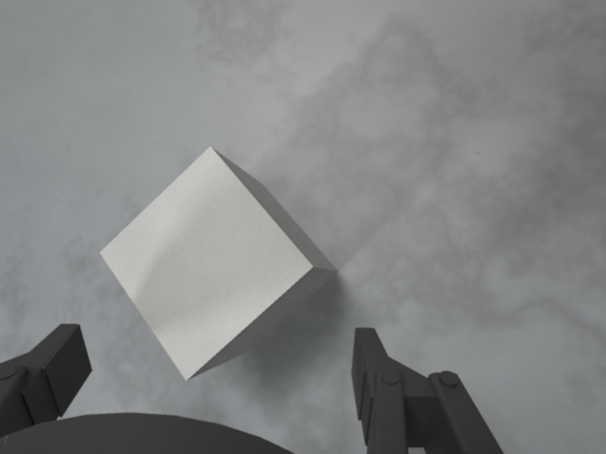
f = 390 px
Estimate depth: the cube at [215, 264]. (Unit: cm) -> 12.9
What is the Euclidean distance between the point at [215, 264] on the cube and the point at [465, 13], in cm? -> 15.9
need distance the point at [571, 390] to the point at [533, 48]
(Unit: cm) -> 14.2
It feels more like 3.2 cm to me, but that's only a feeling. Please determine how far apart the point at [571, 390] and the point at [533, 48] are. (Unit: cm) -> 14.2
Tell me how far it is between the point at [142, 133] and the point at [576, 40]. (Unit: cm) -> 20.9
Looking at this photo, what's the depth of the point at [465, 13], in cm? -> 17.8
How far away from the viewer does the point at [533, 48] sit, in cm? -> 16.9
